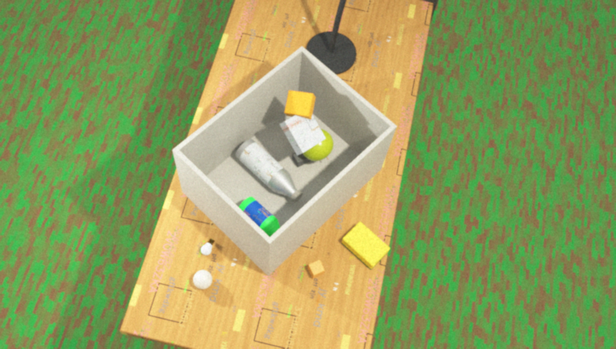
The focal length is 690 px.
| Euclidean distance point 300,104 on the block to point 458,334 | 3 ft |
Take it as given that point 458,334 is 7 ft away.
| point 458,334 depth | 7 ft |
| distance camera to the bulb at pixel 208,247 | 5 ft |
